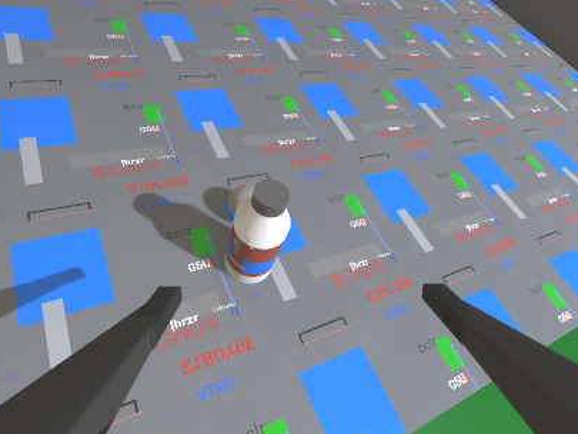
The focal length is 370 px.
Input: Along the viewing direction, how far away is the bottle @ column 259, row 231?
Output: 30.2 centimetres
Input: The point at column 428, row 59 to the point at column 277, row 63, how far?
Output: 36.7 centimetres
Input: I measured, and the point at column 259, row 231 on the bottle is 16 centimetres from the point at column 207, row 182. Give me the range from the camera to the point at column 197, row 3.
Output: 68.4 centimetres
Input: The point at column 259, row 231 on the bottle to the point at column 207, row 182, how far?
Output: 16 centimetres
